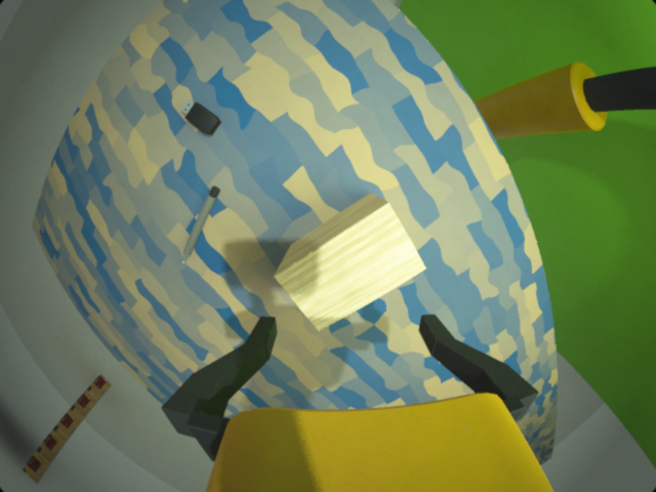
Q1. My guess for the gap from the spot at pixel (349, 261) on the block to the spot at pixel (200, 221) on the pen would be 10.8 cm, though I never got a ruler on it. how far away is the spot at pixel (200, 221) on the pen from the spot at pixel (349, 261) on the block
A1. Approx. 14.8 cm.

